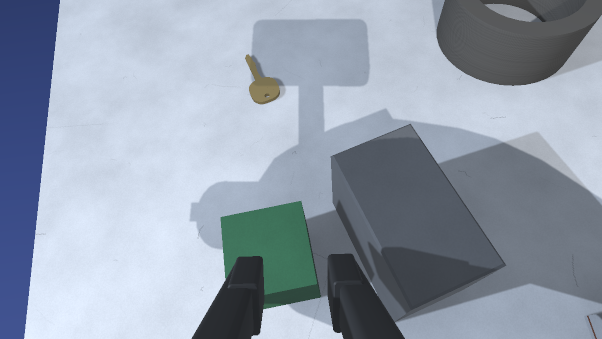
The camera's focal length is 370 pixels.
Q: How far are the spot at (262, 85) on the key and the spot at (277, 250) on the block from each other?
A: 15 cm.
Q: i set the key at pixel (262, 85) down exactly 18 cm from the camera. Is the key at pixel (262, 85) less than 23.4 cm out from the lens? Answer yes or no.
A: Yes.
